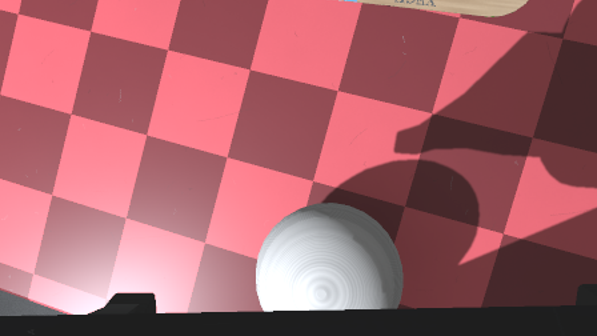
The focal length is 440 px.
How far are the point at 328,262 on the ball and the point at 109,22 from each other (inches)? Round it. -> About 6 in.
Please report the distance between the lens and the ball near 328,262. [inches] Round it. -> About 6 in.
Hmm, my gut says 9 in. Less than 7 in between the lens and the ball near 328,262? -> Yes.
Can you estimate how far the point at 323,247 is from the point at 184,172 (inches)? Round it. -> About 4 in.
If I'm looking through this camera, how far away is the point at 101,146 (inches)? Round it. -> About 9 in.
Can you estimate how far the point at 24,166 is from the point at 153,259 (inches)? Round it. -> About 3 in.
